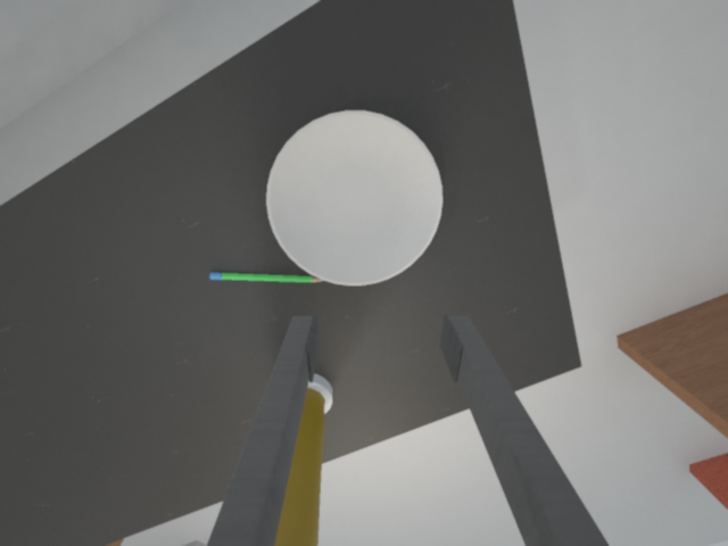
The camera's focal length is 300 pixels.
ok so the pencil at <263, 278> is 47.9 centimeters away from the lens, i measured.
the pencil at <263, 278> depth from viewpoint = 47.9 centimeters
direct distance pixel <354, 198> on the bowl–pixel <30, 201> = 44.9 centimeters
